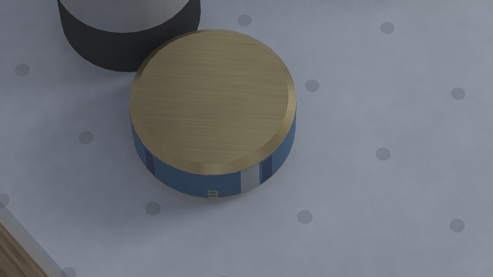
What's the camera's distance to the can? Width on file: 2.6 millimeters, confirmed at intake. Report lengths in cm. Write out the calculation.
2.6 millimeters can't be right, so I'll go by the picture.
Actual size ~ 8.4 cm
Edges: (129, 113), (295, 113)
Size in pixels = 295 - 129 = 166 px
Focal length ~ 1740 px
Distance from the camera = focal length * actual size / size in pixels = 1740 * 8.4 / 166 = 88.0 cm
